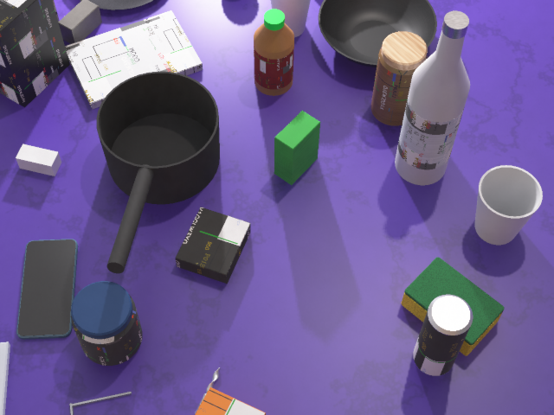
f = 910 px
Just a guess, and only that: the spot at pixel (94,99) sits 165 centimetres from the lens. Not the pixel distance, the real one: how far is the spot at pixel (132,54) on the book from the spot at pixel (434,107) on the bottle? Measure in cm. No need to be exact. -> 52 centimetres
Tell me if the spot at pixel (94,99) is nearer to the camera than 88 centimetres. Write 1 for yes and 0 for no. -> 0
